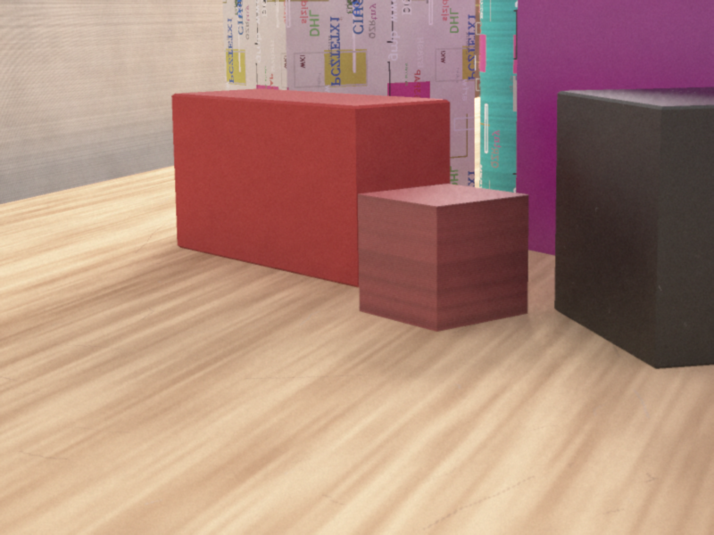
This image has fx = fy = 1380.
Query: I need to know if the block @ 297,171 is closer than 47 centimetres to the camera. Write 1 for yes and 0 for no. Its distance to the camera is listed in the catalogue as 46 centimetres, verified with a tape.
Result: 1
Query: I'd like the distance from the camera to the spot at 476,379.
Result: 33 centimetres
